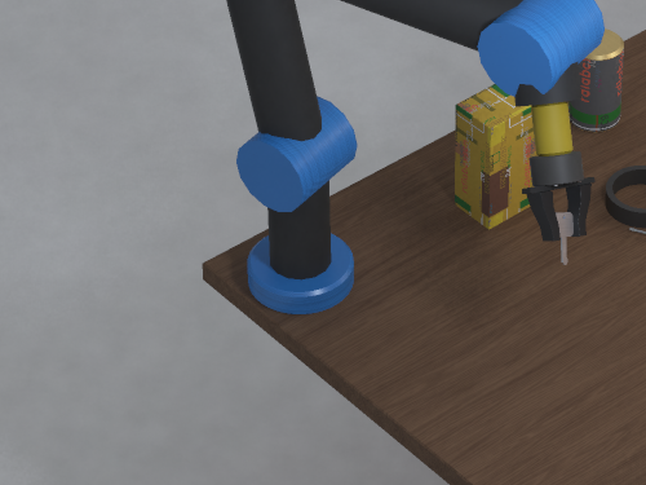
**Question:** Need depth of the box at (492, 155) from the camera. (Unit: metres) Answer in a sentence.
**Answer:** I'd say 3.64 metres.

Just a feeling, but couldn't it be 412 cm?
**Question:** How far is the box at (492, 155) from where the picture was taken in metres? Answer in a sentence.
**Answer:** Its depth is about 3.64 metres.

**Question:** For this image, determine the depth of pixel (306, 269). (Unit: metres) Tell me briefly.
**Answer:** Maybe 3.58 metres.

